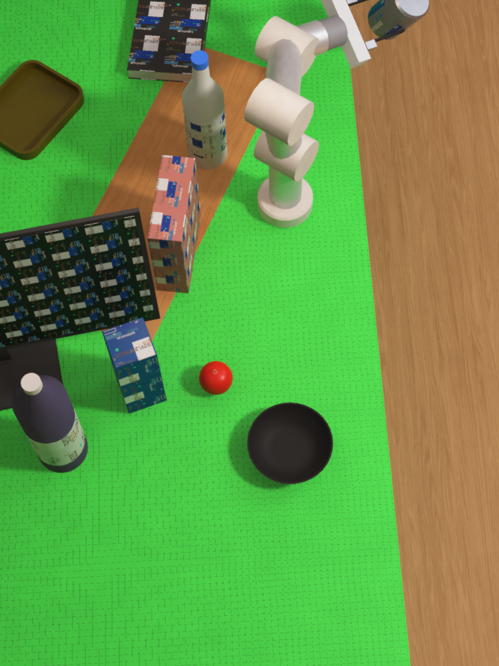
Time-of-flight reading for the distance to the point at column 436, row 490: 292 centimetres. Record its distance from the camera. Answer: 292 centimetres
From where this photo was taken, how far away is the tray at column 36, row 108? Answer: 241 centimetres
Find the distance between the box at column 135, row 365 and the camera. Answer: 198 centimetres
